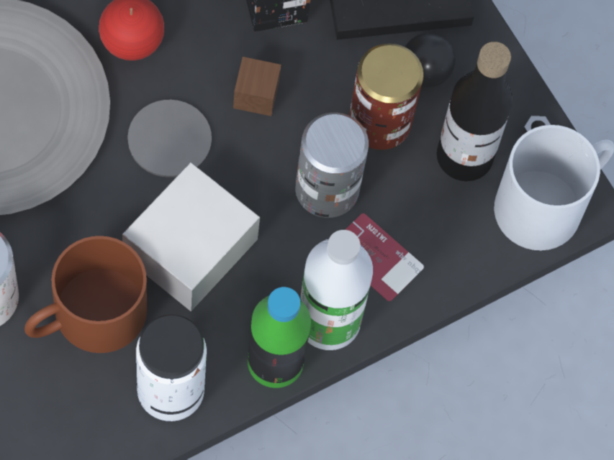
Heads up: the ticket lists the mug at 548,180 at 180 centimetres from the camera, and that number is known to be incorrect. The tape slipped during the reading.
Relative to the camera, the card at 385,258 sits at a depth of 235 centimetres.
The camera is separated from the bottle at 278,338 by 218 centimetres.
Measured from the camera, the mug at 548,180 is 240 centimetres away.
